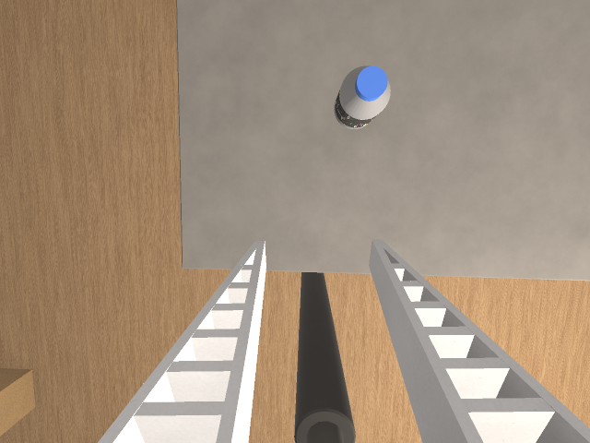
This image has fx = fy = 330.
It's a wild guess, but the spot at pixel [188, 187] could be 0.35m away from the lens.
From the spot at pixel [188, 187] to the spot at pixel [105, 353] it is 1.414m.
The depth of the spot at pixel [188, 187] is 0.455m.
